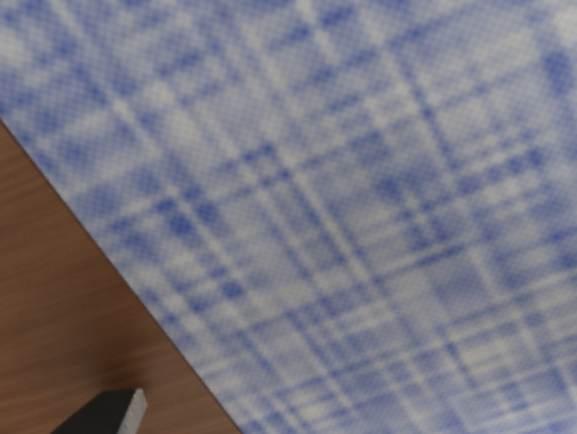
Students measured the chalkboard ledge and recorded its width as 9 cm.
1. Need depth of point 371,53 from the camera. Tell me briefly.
Maybe 9.1 cm.
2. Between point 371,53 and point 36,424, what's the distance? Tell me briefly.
10.5 cm
